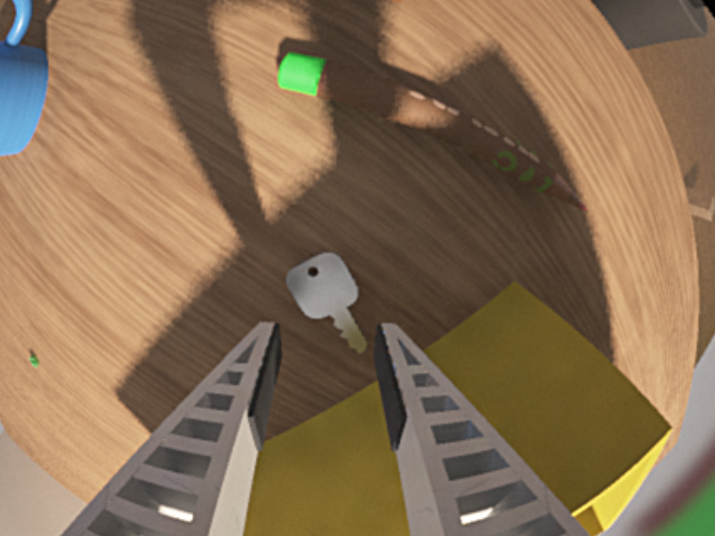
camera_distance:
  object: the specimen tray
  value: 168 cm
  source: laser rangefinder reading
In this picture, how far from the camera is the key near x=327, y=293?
10.6 cm
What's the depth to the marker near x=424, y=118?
7.9 cm
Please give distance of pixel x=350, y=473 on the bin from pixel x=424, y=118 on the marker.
12.6 cm
